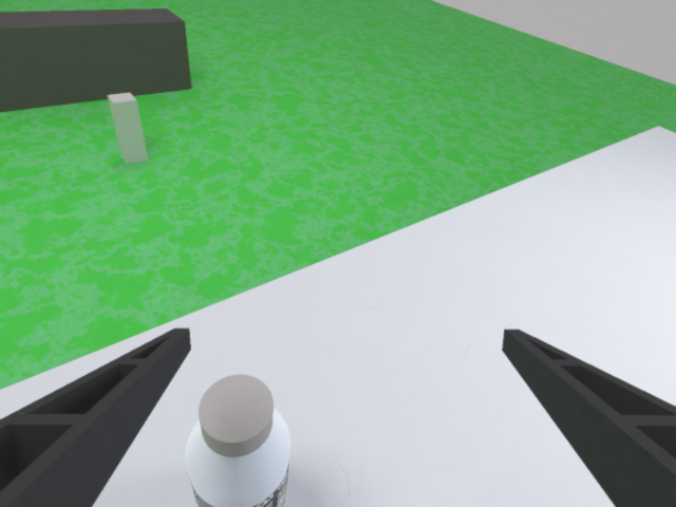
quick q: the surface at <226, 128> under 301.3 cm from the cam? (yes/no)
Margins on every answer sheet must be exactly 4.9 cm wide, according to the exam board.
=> yes
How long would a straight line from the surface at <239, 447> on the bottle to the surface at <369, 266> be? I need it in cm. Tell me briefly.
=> Looks like 27 cm.
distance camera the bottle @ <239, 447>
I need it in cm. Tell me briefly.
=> Looks like 16.6 cm.
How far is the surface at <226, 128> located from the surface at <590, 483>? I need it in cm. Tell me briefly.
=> Approximately 197.6 cm.
